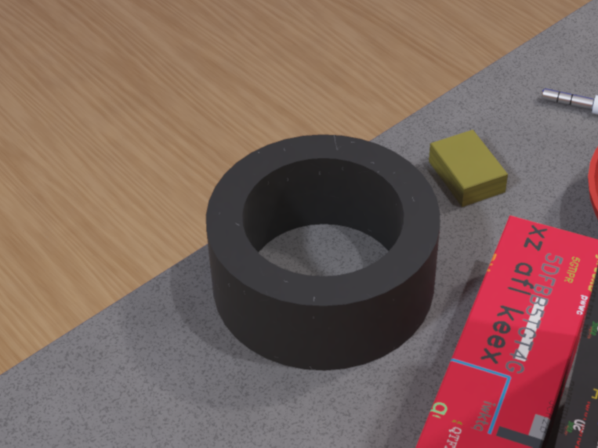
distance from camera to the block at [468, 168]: 65.5 cm
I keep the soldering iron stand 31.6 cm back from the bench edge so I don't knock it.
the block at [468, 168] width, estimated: 3 cm
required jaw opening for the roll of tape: 10.5 cm
